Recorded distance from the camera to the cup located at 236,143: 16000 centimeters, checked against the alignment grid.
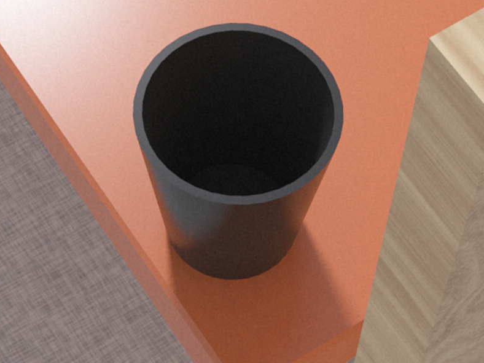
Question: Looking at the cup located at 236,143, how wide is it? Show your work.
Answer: 16000 centimeters can't be right, so I'll go by the picture.
Depth ≈ 57.7 cm
Endpoints: (133, 102), (318, 187)
Span in the image = √((318 − 133)² + (187 − 102)²) = 204 px
Focal length ≈ 1760 px
Real span = depth × span in the image / focal length = 57.7 × 204 / 1760 = 6.7 cm
